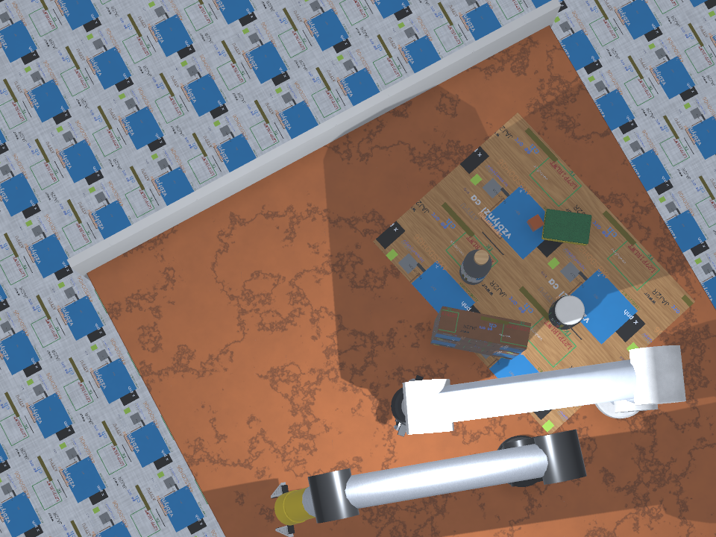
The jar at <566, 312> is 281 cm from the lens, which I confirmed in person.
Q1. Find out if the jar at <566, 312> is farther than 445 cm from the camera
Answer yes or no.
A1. No.

